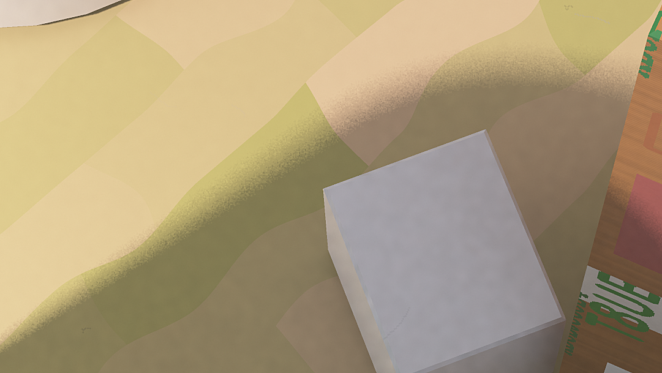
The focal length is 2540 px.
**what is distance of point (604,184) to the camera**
Approx. 0.531 m.

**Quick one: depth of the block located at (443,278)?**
Approx. 0.481 m.

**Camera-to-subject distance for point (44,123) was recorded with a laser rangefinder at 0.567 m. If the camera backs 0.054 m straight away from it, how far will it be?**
0.621 m.

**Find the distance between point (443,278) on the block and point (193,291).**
Approx. 0.071 m.

